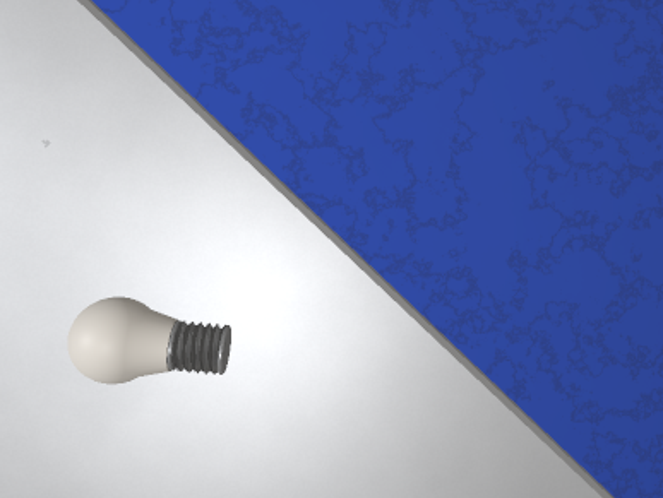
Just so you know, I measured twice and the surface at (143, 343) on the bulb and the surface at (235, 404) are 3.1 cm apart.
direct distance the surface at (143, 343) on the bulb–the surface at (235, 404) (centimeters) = 3.1
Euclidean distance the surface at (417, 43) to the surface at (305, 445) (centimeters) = 57.6
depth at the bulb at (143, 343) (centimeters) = 14.2
